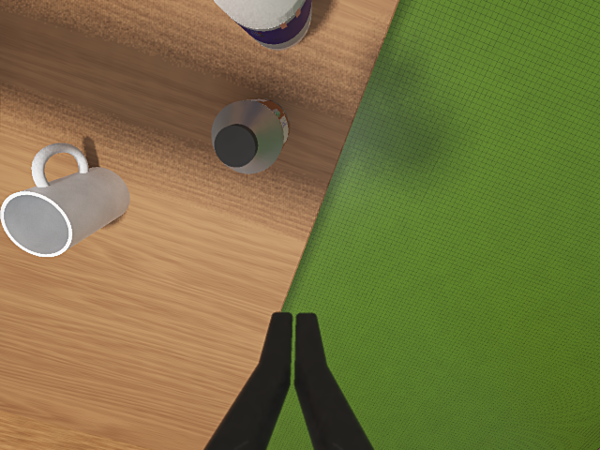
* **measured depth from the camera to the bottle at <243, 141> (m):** 0.24
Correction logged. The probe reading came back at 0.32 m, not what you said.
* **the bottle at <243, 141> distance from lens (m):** 0.32
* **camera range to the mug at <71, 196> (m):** 0.44
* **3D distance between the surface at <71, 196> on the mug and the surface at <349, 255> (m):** 1.3
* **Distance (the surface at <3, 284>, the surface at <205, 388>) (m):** 0.45
